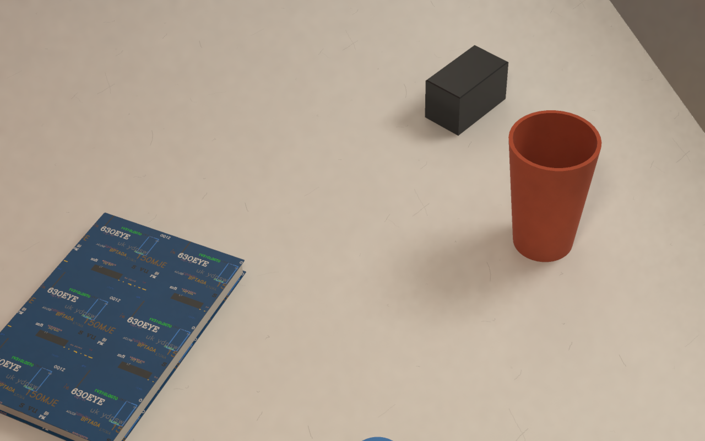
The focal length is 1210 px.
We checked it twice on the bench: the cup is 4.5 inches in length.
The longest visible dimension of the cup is 4.5 inches.
